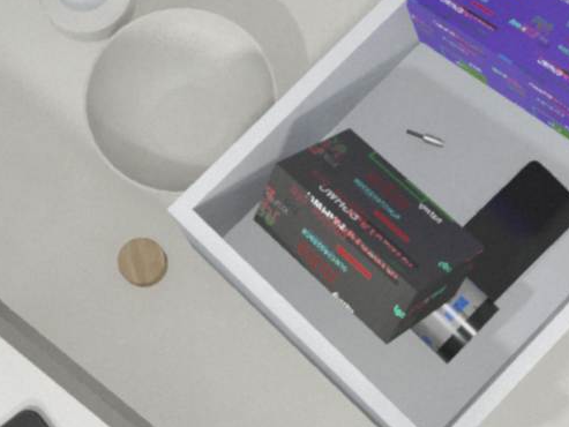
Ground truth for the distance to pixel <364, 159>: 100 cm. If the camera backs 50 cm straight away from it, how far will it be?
That comes to 150 cm.
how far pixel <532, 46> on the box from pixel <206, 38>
32.9 cm
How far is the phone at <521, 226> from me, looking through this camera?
110.5 cm.
